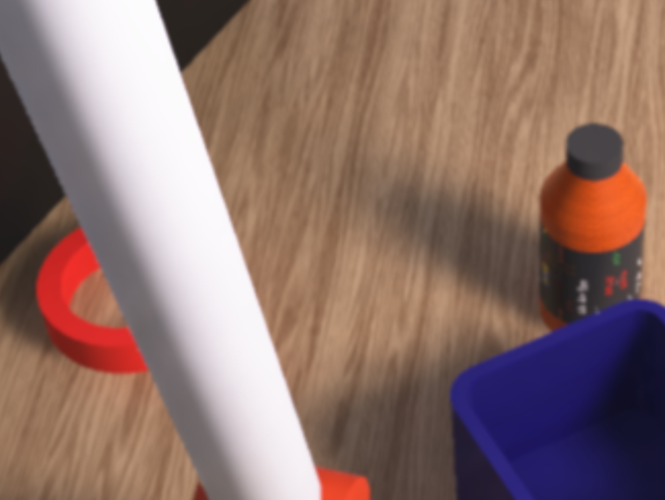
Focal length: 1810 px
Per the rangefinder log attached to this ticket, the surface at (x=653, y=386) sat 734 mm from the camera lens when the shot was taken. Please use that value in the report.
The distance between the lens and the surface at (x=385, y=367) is 782 mm.
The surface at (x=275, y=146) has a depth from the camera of 882 mm.
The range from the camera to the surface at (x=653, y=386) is 734 mm.
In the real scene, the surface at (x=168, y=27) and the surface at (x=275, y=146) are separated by 77 mm, point to point.
